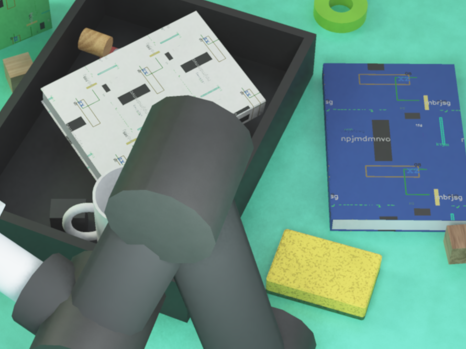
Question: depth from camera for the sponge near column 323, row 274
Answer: approx. 1.58 m

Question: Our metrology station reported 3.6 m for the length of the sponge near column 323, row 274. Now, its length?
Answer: That 3.6 m doesn't fit this picture. I'd estimate 0.12 m.

